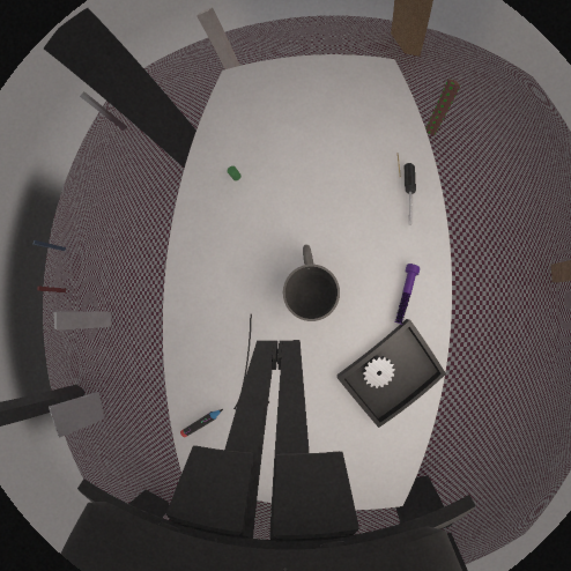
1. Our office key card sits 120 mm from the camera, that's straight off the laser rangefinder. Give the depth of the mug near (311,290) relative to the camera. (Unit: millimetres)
Roughly 361 mm
